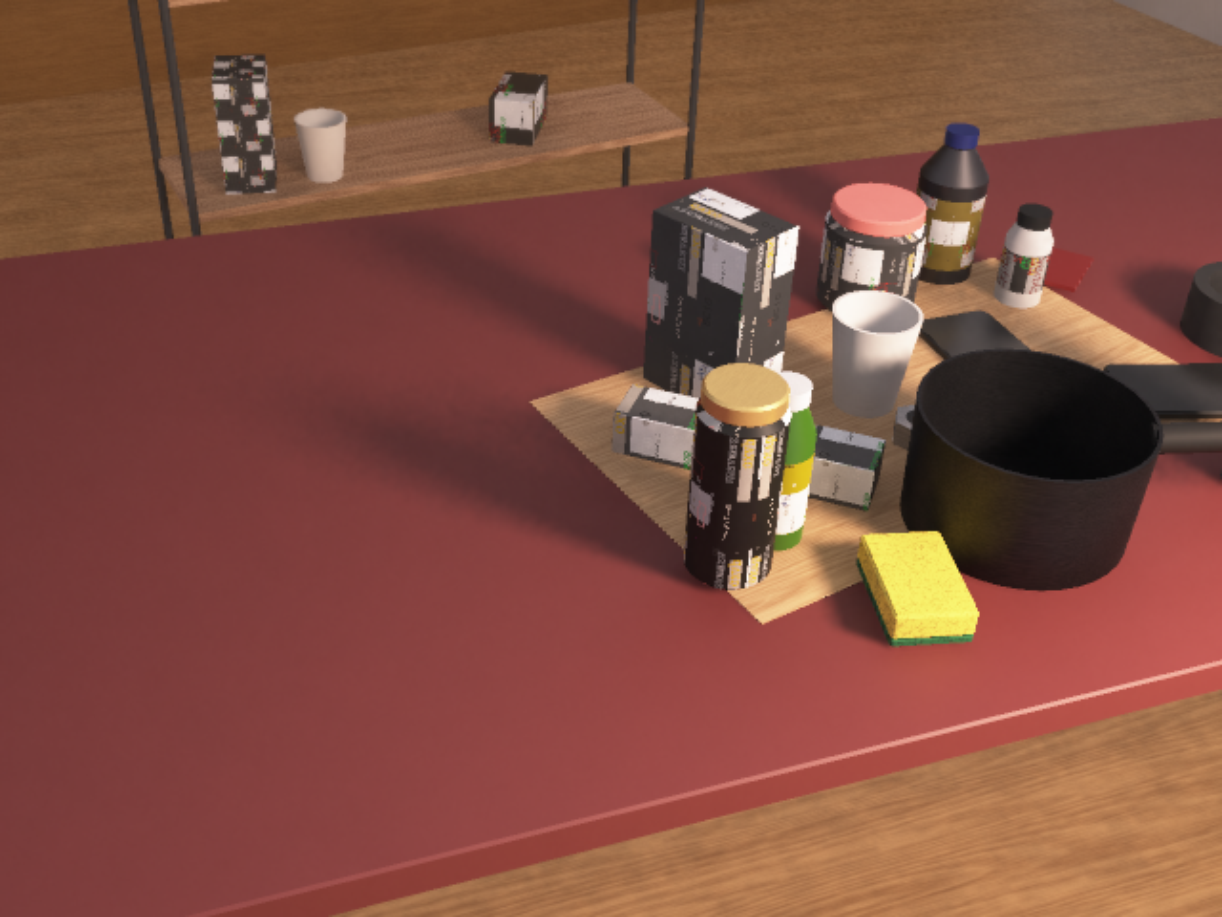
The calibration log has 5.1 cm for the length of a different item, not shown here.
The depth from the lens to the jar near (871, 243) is 125.2 cm.
